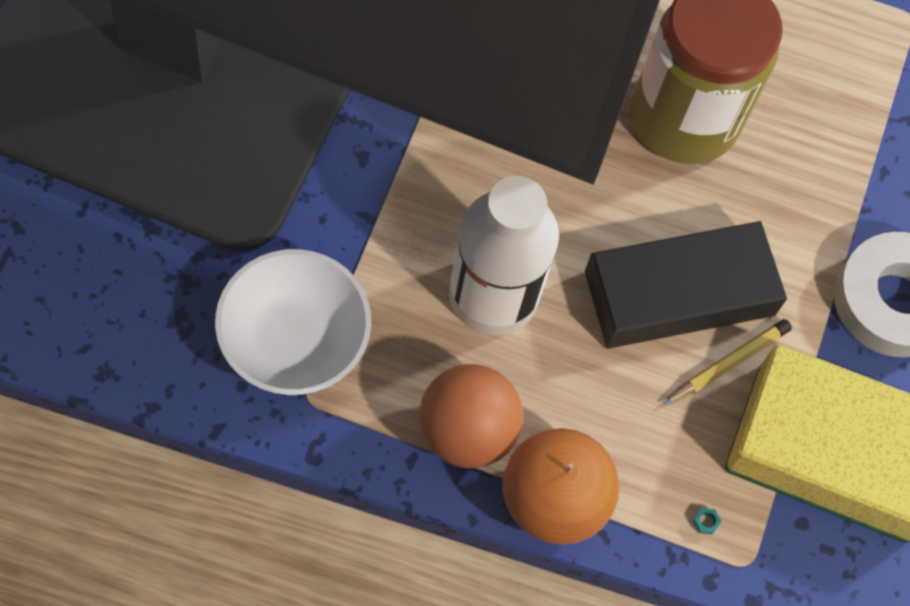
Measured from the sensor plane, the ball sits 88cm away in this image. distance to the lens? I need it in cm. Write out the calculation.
Depth ≈ 88.0 cm (your figure)
No estimate is needed, so the answer is 88.0 cm.
